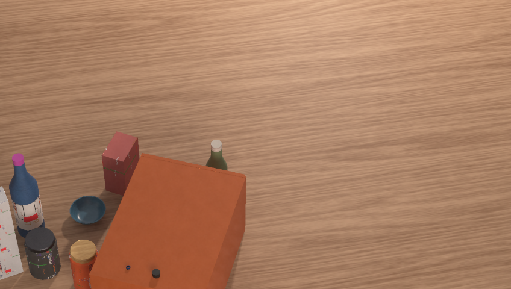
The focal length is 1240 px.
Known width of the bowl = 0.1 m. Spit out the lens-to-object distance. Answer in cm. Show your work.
Real size = 10.0 cm (given)
Endpoints: (70, 210), (105, 210)
Size in pixels = 105 − 70 = 35 px
Depth = focal length × real size / size in pixels = 1240 × 10.0 / 35 = 354.3 cm
